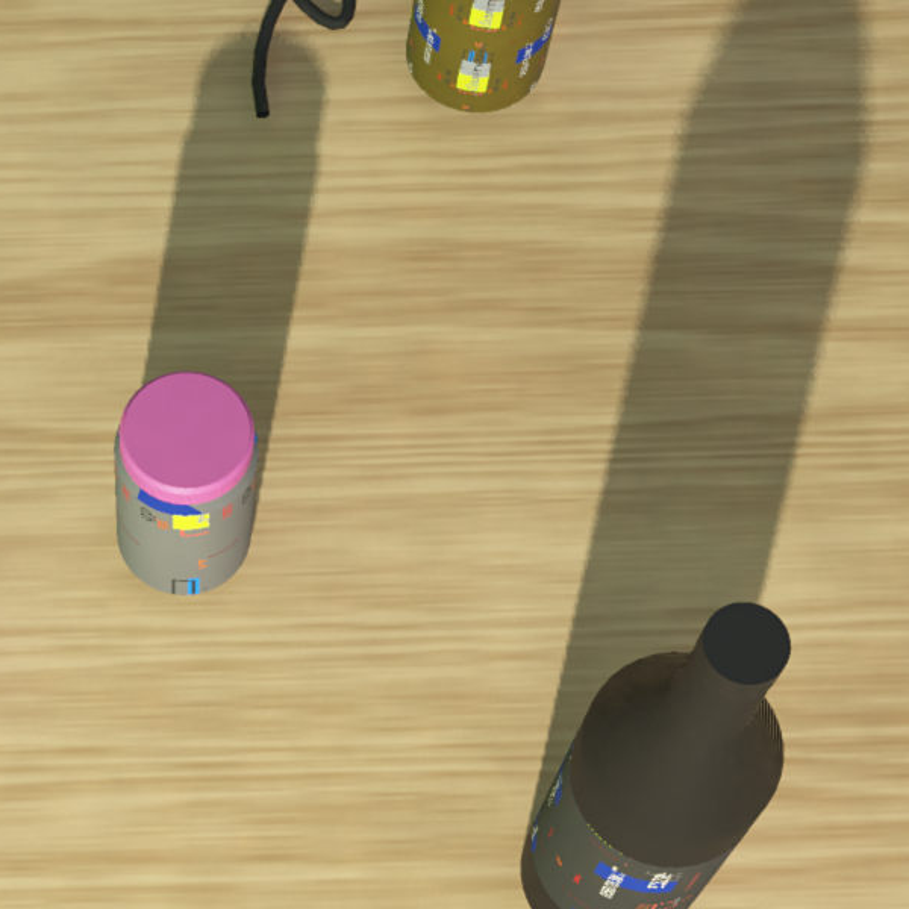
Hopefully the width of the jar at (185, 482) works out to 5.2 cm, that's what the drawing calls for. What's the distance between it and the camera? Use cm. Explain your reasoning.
Actual size ≈ 6.0 cm
Opposite edges: (115, 483), (255, 483)
Size in pixels = 255 - 115 = 140 px
Focal length ≈ 2650 px
Depth = focal length × actual size / size in pixels = 2650 × 6.0 / 140 = 113.6 cm
